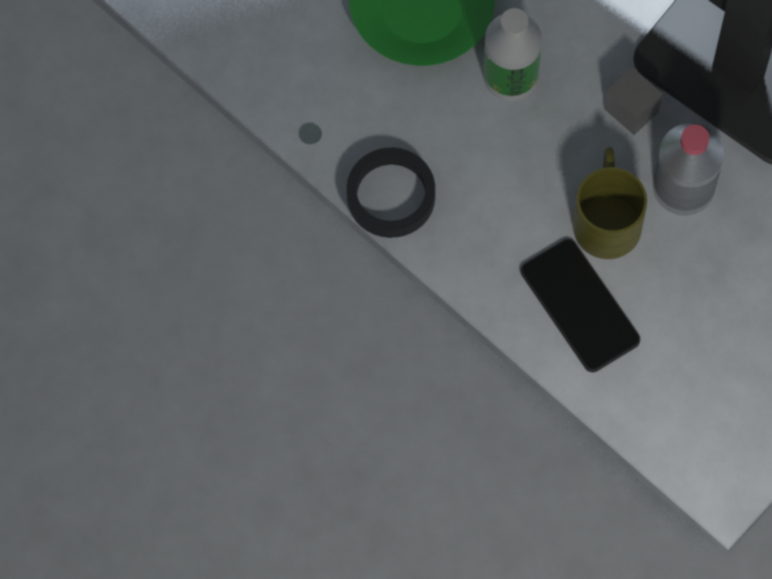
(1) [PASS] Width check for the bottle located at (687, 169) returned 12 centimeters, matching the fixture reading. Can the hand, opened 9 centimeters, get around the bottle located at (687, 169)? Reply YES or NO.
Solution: NO
